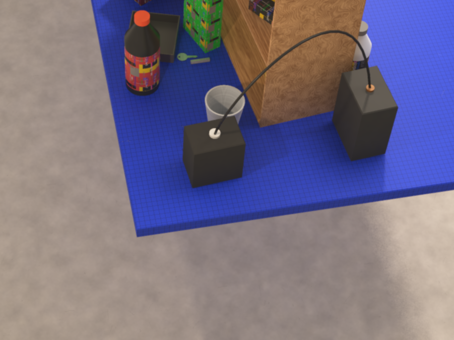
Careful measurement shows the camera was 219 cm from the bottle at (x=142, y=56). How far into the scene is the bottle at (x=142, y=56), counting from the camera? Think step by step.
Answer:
Depth = 219.0 cm (given)
So the depth is 219.0 cm.
